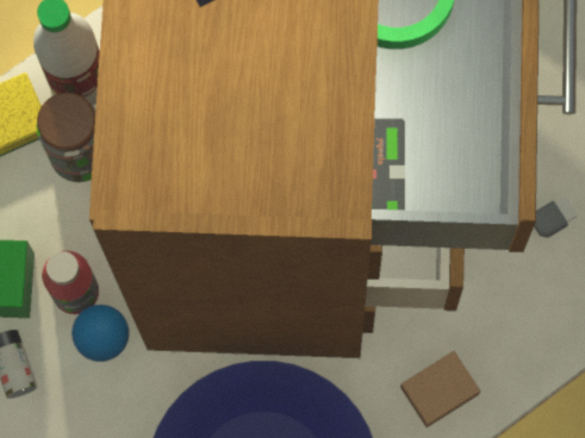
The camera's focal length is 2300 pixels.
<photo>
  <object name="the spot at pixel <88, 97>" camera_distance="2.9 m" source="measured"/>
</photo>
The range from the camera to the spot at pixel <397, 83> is 2.39 m.
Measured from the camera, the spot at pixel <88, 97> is 2.9 m away.
